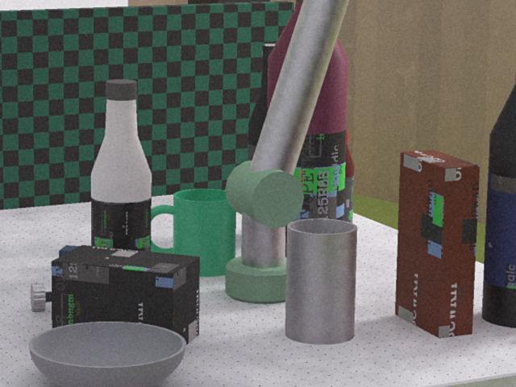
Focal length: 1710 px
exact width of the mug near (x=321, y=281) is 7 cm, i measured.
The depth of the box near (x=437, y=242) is 176 cm.
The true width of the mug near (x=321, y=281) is 7 cm.
